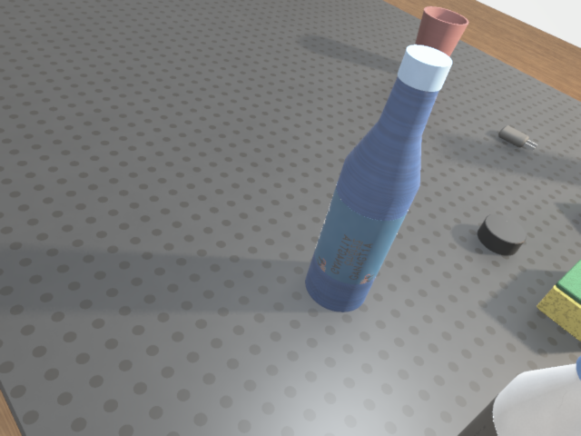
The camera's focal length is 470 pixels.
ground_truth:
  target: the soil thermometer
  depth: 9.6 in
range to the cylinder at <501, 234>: 20.8 in
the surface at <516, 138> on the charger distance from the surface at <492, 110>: 4.5 in
